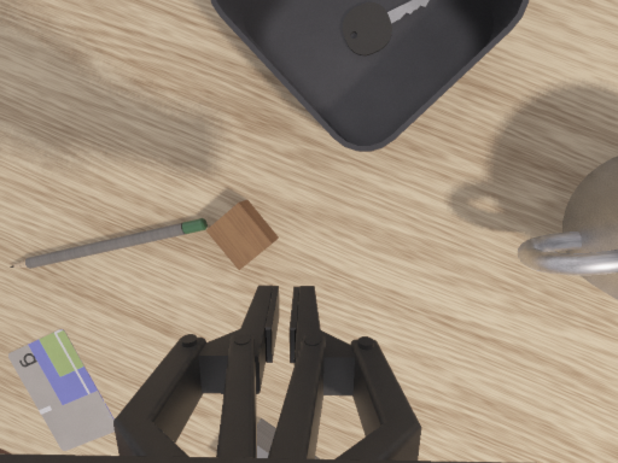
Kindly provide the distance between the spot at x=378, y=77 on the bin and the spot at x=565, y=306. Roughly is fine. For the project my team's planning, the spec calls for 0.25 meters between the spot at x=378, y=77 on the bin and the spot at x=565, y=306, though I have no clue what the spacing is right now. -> about 0.18 meters
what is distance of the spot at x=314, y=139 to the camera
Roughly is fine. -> about 0.27 meters
